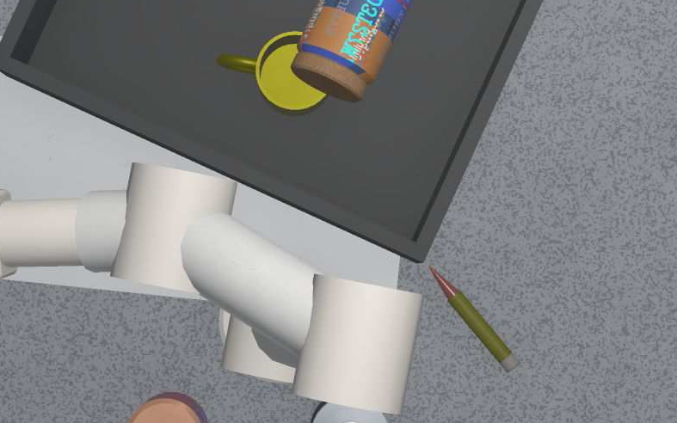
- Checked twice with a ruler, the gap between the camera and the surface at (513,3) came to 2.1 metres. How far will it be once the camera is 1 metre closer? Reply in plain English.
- It works out to 1.1 metres.
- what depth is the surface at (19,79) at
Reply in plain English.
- The scene depth at the surface at (19,79) is 2.02 metres.
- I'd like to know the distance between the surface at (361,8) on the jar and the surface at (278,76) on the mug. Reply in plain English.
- A straight line from the surface at (361,8) on the jar to the surface at (278,76) on the mug would be 0.16 metres long.
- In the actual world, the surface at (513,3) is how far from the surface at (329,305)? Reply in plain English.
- The straight-line distance between the surface at (513,3) and the surface at (329,305) is 0.48 metres.
